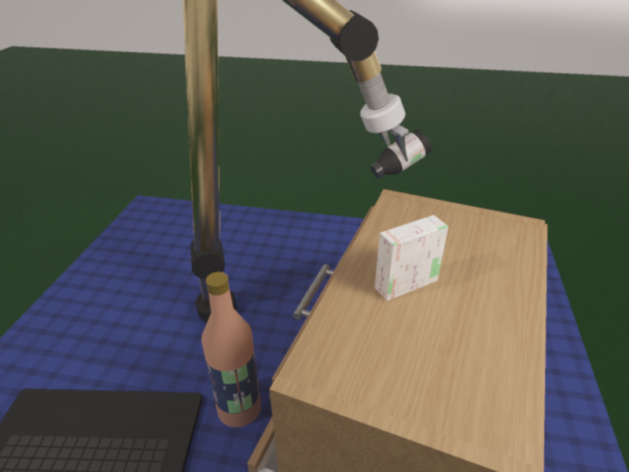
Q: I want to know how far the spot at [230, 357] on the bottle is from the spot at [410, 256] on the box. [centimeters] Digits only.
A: 31.7
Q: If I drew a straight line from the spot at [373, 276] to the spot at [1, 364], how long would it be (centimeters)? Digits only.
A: 77.1
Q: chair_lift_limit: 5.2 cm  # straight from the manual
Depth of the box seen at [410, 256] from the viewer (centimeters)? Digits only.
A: 53.3
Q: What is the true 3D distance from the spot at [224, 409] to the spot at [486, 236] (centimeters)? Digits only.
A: 49.5
